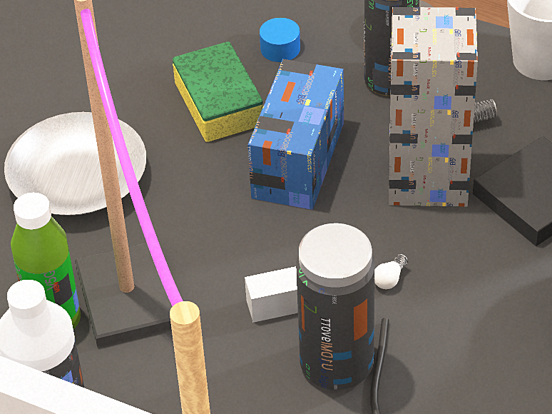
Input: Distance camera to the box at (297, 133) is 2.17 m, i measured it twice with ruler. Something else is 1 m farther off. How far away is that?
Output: 3.17 m.
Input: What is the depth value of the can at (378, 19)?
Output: About 2.25 m.
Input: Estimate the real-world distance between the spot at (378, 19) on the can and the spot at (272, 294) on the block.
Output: About 0.42 m.
